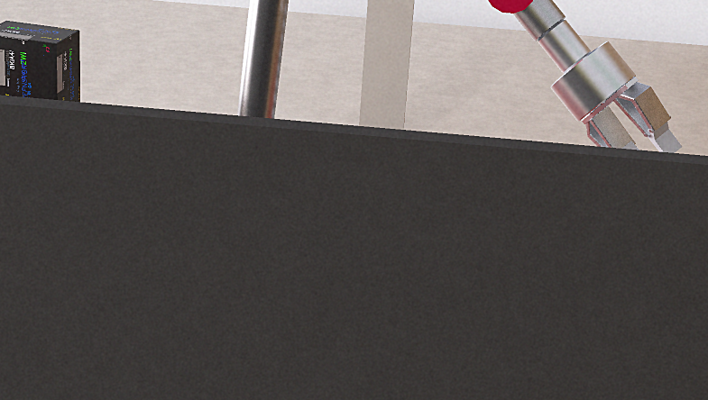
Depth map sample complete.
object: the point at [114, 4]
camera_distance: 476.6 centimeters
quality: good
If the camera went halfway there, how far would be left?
238.3 centimeters
